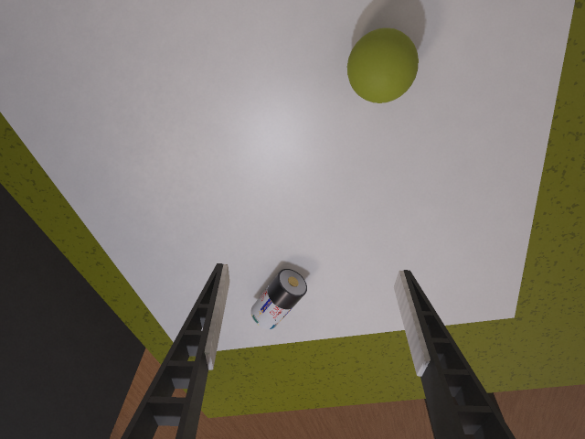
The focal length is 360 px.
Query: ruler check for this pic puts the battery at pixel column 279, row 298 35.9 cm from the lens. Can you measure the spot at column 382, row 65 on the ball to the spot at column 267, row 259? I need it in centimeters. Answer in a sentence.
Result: The spot at column 382, row 65 on the ball and the spot at column 267, row 259 are 22.1cm apart.
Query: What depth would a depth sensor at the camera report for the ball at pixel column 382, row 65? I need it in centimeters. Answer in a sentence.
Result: Measured from the camera, the ball at pixel column 382, row 65 is 21.2cm away.
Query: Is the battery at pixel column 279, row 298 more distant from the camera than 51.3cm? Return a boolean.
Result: False
